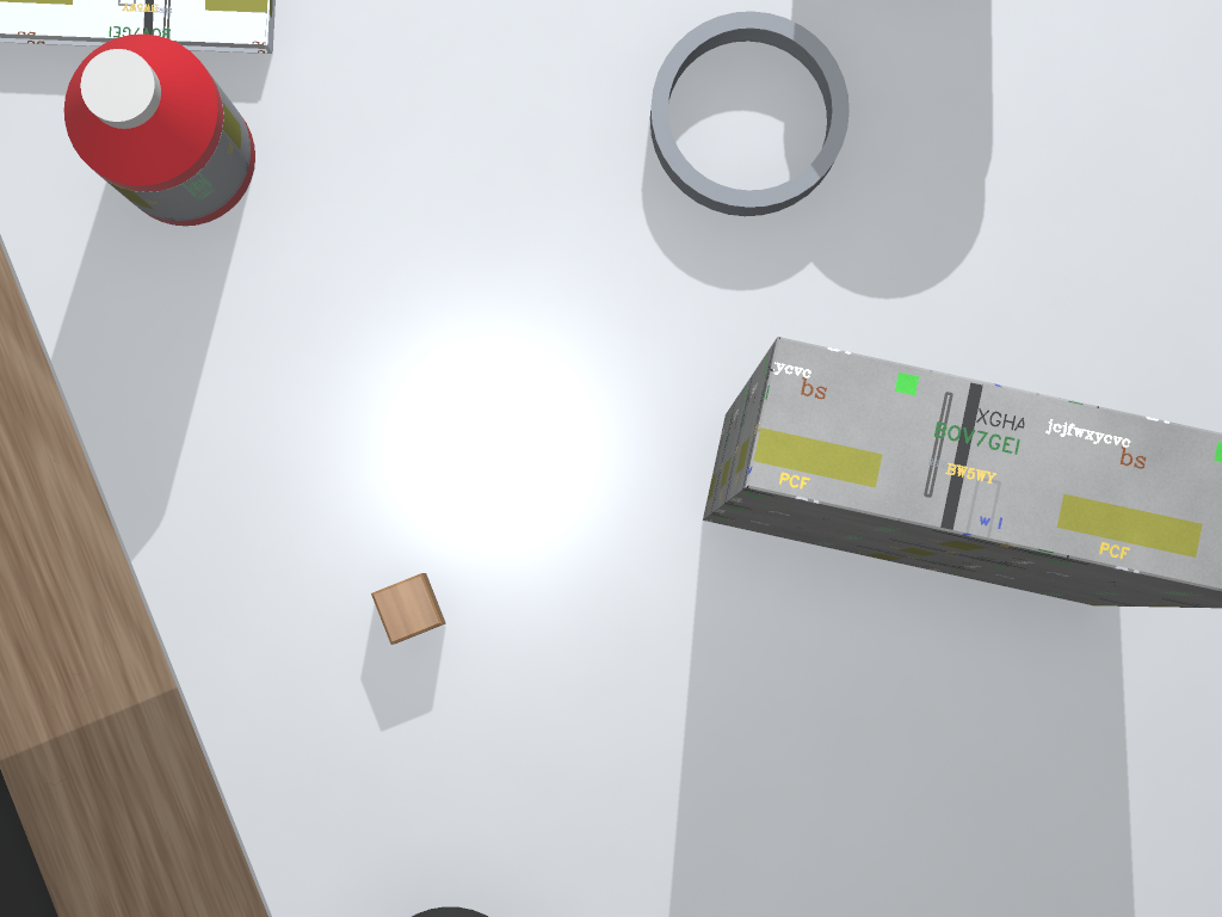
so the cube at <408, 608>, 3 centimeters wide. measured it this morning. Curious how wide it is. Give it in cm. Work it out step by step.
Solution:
Actual size ≈ 3.0 cm (as stated)
No estimate is needed, so the answer is 3.0 cm.
